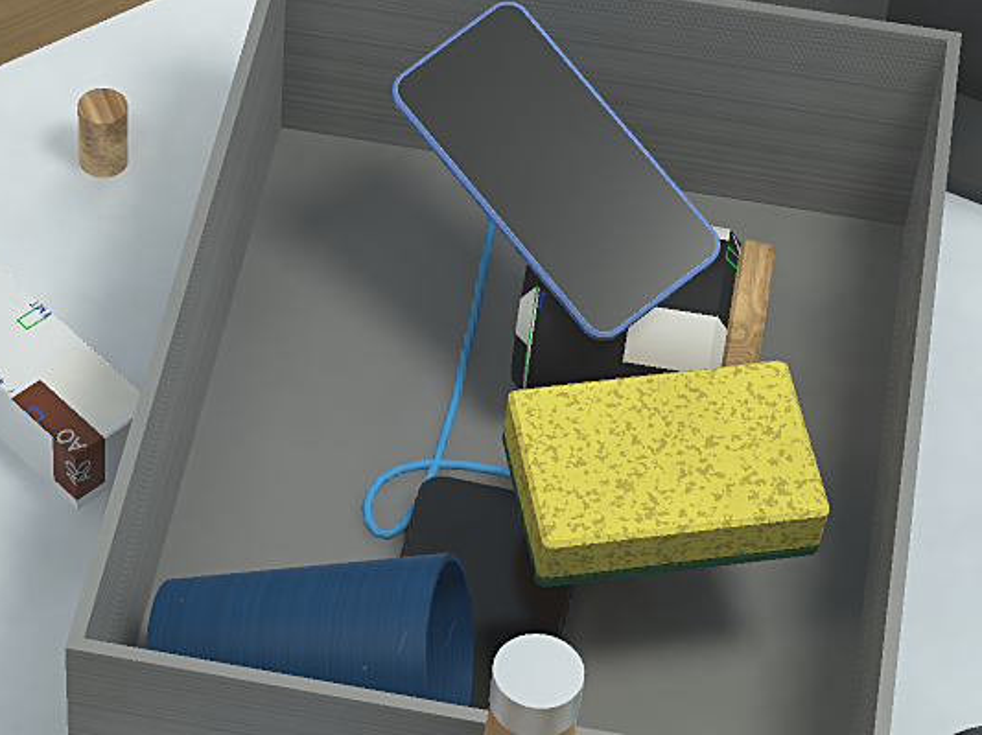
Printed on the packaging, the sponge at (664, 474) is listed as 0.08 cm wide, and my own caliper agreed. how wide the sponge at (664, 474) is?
That 0.08 cm doesn't fit this picture. I'd estimate 0.08 m.
